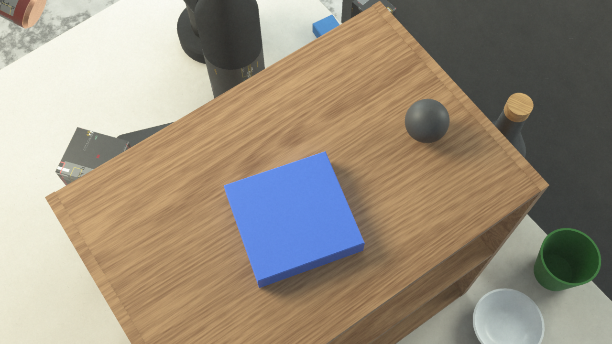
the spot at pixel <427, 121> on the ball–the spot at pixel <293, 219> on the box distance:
0.155 m
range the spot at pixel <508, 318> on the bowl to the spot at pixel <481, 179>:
0.413 m
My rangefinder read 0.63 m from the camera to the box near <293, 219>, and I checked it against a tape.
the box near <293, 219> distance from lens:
0.63 m
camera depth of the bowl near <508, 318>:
1.001 m
